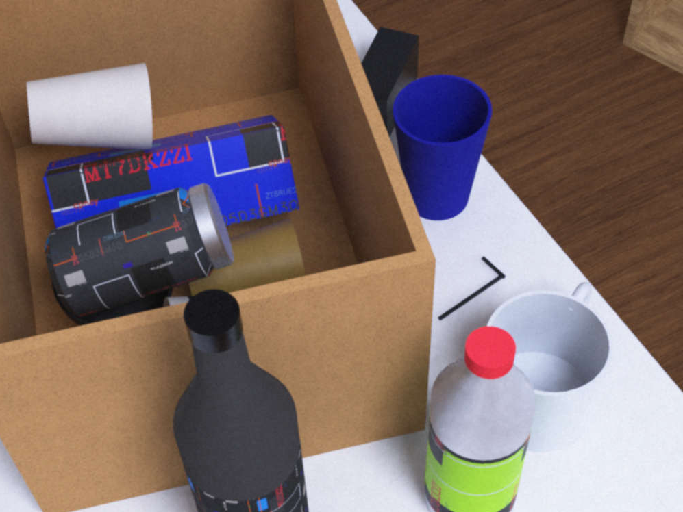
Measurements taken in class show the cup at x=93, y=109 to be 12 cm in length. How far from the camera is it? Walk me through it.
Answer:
True size = 12.0 cm (as stated)
Endpoints: (29, 116), (150, 106)
Apparent size = √((150 - 29)² + (116 - 106)²) = 121 px
Focal length ≈ 1150 px
Depth = focal length × true size / apparent size = 1150 × 12.0 / 121 = 114.0 cm
